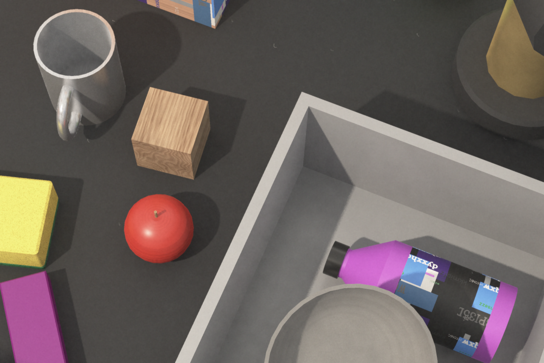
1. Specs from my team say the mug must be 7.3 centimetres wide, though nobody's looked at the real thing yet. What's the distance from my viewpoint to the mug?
~103.7 centimetres
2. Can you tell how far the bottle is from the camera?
~88.6 centimetres
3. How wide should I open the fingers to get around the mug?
~6.9 centimetres
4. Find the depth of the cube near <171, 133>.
~96.1 centimetres
